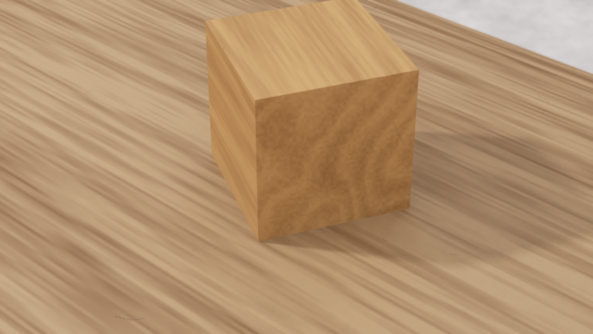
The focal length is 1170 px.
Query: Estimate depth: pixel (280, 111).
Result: 39.4 centimeters
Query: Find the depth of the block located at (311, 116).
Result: 39.9 centimeters
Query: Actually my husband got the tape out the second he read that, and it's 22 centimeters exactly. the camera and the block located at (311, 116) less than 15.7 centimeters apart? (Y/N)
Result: N
